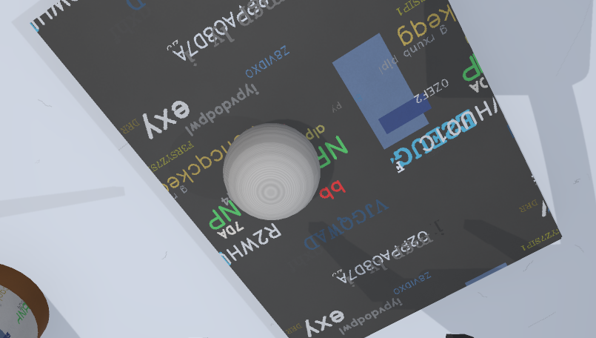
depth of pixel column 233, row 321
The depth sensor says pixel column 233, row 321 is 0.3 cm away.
About 0.3 m, going by the photo. Is 0.3 cm a typo?
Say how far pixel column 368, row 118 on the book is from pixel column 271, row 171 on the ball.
about 0.06 m
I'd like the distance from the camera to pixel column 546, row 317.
about 0.3 m
